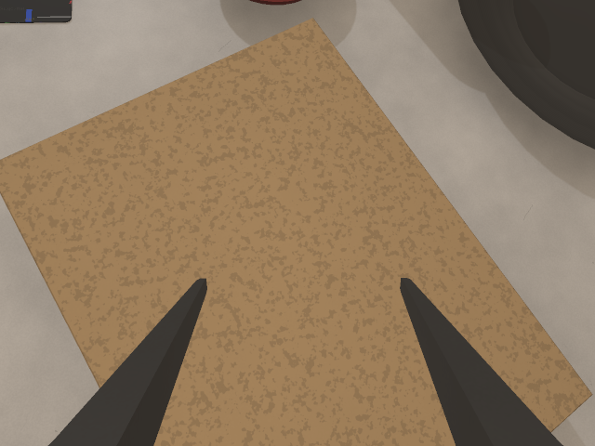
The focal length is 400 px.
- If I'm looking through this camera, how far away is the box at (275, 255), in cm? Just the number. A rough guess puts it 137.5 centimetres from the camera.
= 17.9
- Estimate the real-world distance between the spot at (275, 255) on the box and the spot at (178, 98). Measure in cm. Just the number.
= 9
